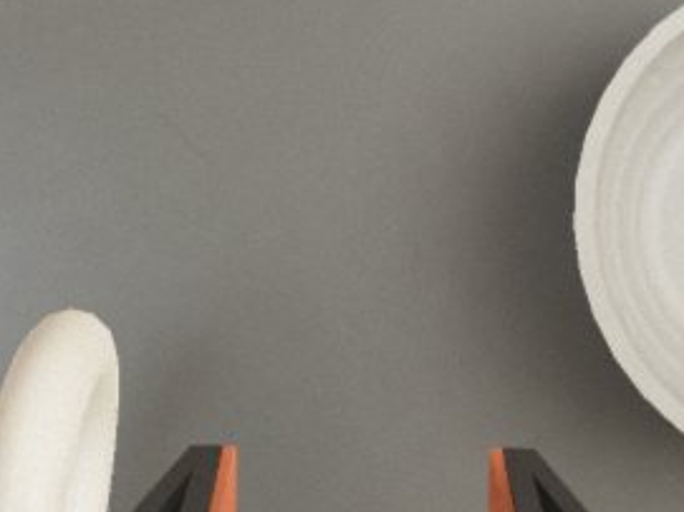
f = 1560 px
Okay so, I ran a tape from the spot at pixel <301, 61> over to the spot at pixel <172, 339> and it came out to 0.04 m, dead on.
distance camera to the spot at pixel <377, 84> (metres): 0.21
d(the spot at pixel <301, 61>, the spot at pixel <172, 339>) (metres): 0.04
